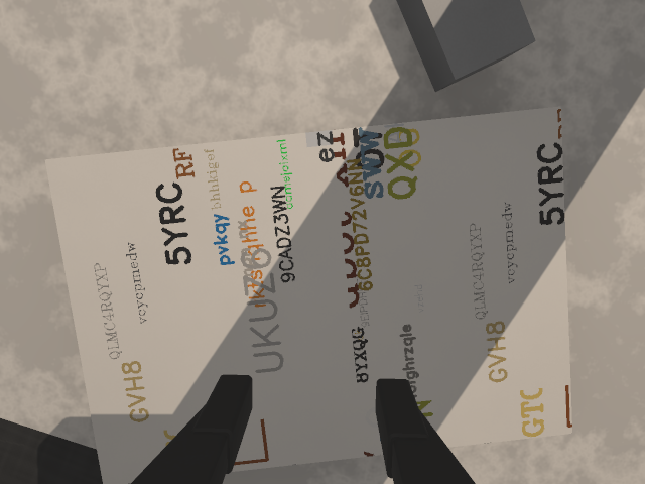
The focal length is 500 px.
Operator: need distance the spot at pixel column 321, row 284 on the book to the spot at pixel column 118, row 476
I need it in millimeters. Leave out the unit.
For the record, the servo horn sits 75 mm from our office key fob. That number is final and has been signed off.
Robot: 130
